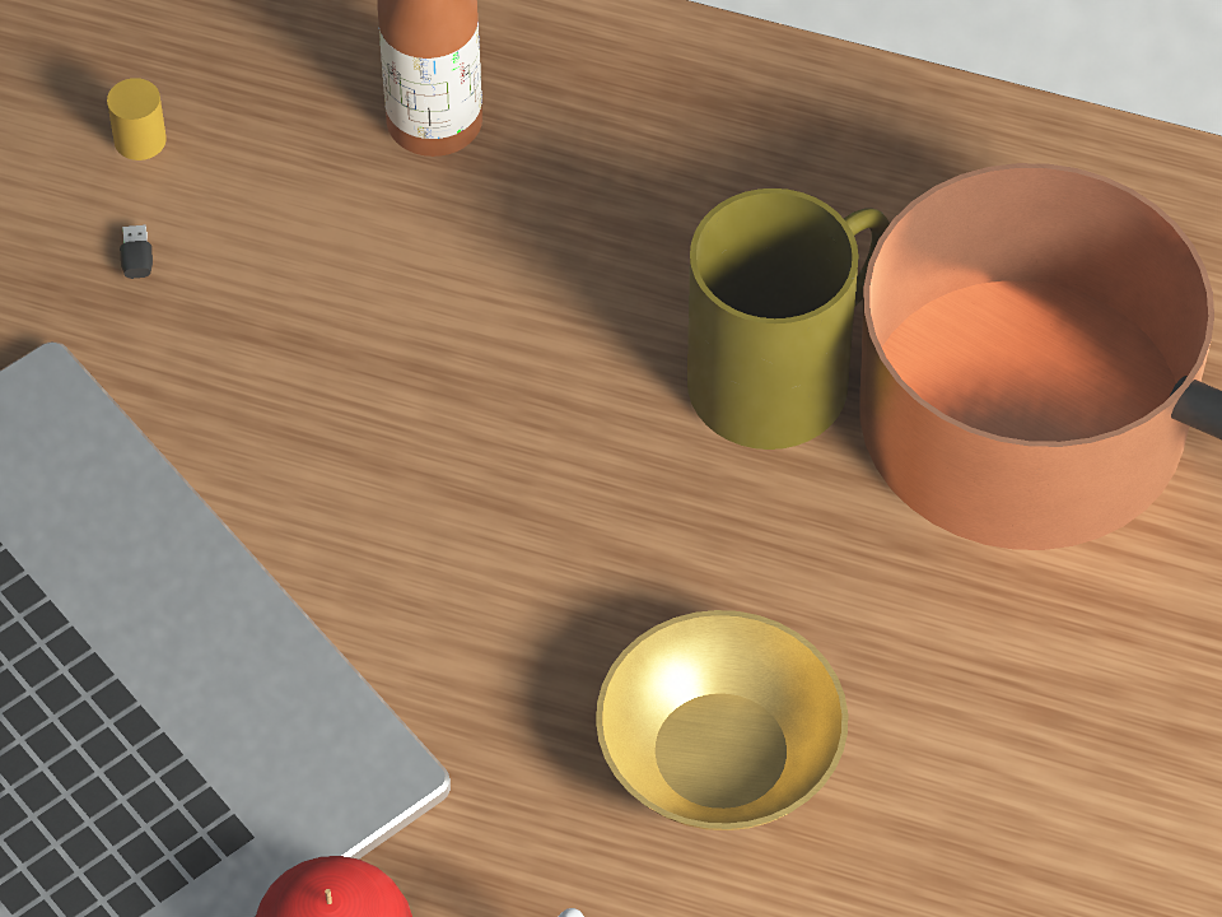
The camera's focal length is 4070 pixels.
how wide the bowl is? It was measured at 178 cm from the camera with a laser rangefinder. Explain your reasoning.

Distance from the camera ~ 178.0 cm, as given
Endpoints: (596, 720), (847, 720)
Size in the image = 847 - 596 = 251 px
Physical size = distance from the camera * size in the image / focal length = 178.0 * 251 / 4070 = 11.0 cm
